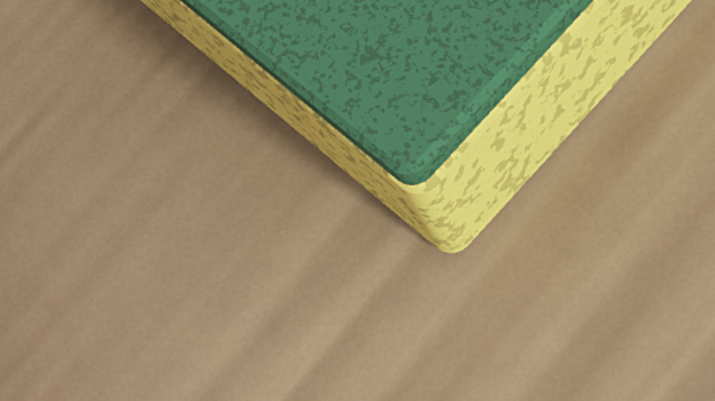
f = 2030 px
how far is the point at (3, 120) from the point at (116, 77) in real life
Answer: 1.9 cm
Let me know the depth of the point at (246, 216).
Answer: 30.4 cm
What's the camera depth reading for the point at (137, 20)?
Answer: 32 cm
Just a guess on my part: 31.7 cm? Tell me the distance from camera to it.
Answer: 32 cm
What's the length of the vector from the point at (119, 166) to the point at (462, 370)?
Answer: 6.4 cm
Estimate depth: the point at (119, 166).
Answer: 31.2 cm
